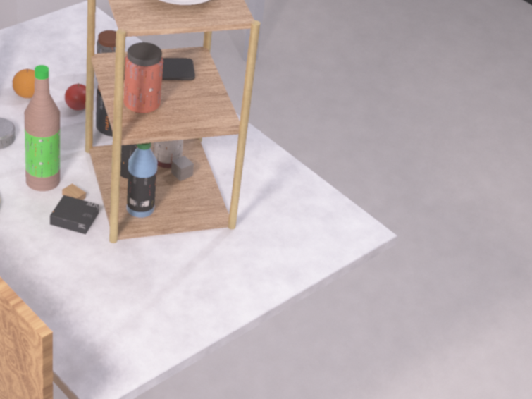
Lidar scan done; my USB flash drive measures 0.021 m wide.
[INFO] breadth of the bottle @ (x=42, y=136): 0.07 m
